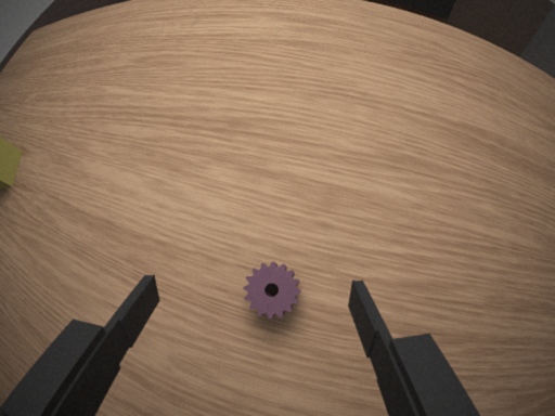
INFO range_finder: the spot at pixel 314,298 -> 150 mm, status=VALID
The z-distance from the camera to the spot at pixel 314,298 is 150 mm.
